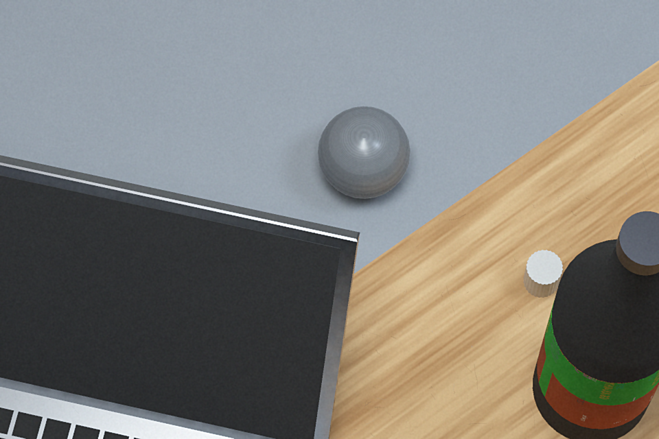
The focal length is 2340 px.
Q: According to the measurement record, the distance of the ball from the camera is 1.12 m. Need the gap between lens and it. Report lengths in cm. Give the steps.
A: Distance = 112.0 cm (as stated)
No estimate is needed, so the answer is 112.0 cm.
